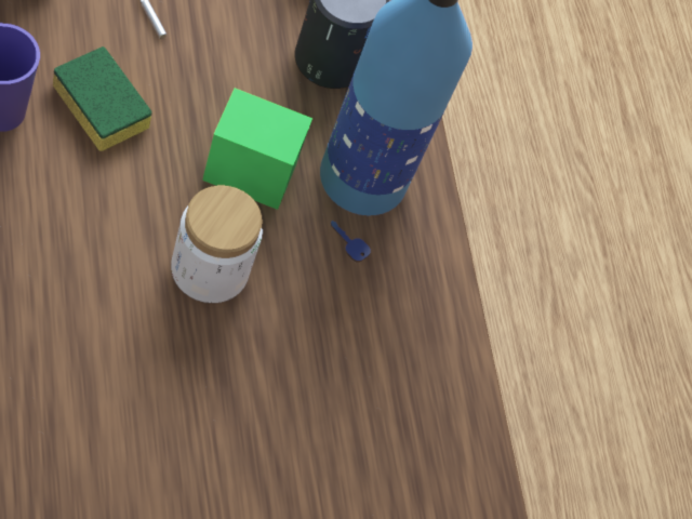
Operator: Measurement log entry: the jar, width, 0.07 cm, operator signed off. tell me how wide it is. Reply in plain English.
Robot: Roughly 0.07 metres. The 0.07 cm figure must have the wrong number or unit.
